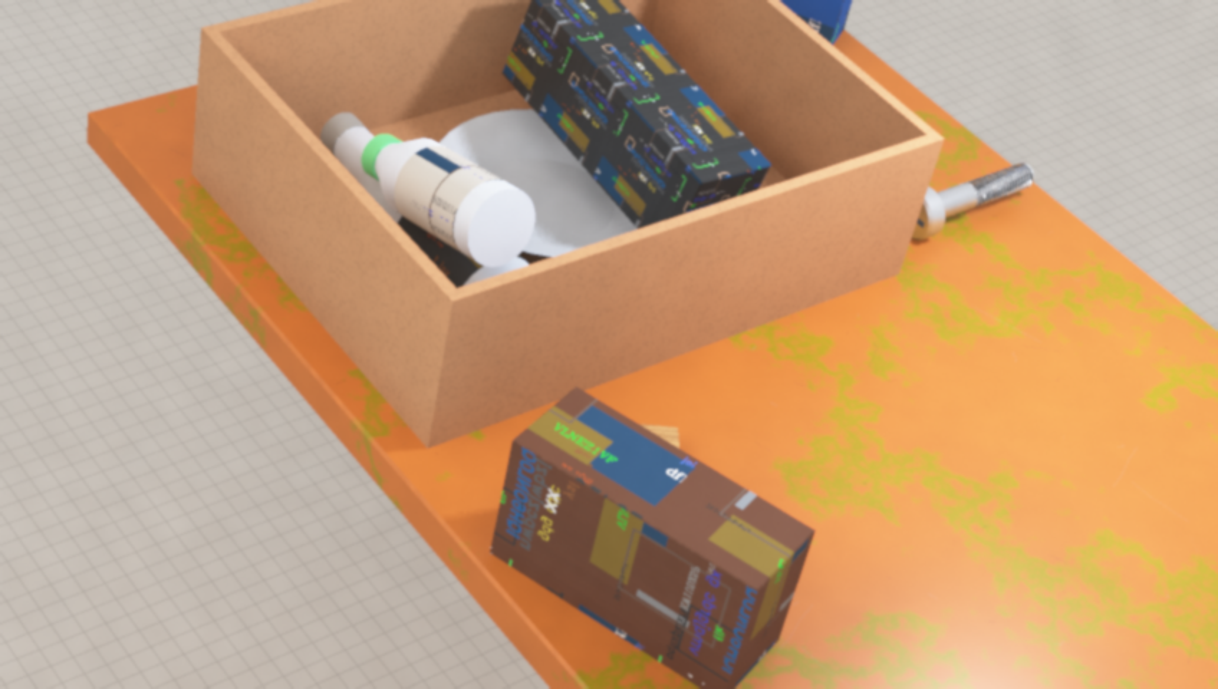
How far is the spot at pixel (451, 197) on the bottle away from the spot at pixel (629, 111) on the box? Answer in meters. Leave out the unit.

0.19

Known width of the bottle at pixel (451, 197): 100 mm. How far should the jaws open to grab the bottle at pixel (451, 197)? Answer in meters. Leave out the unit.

0.1

